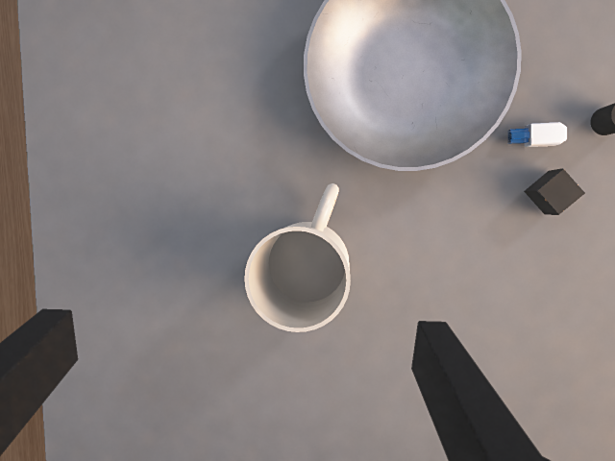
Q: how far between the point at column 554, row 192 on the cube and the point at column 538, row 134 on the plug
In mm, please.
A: 51
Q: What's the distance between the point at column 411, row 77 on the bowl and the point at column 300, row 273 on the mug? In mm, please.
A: 199
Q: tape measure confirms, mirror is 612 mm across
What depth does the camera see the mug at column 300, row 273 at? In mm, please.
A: 407
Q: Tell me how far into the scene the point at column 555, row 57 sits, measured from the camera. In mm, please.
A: 382
